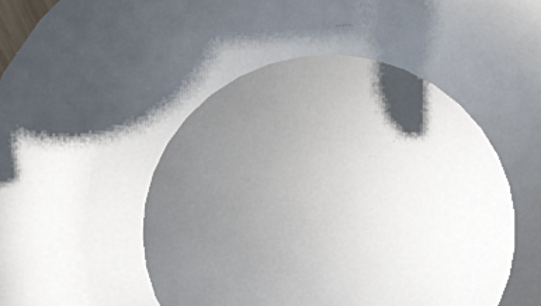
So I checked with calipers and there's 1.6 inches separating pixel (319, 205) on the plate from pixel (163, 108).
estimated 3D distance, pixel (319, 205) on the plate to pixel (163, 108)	1.6 inches
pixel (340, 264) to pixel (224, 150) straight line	1.5 inches
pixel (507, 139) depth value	6.2 inches
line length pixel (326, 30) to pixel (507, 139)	1.9 inches
